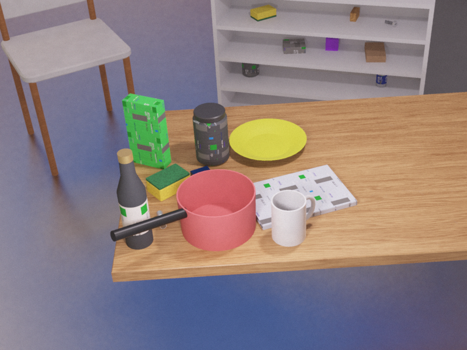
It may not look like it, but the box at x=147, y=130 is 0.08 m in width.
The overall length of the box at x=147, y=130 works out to 0.14 m.
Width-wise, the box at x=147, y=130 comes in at 0.08 m.
